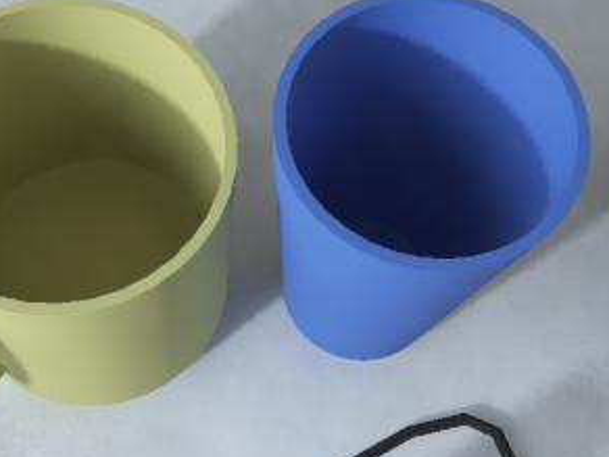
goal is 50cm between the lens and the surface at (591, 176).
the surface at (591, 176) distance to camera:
37cm
